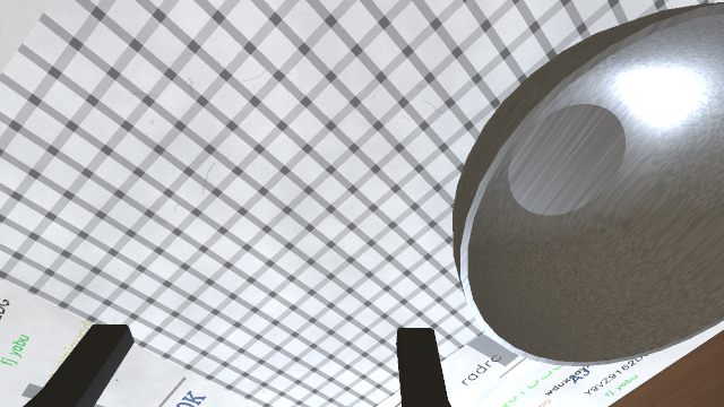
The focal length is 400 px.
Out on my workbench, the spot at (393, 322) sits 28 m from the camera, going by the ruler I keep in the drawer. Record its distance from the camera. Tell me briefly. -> About 27.7 cm, going by the photo. Is 28 m a typo?
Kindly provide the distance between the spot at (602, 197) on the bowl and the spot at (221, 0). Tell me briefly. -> Looks like 23.2 cm.
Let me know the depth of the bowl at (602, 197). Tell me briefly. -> About 24 cm.
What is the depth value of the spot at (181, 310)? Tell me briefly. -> The spot at (181, 310) sits about 25 cm away.
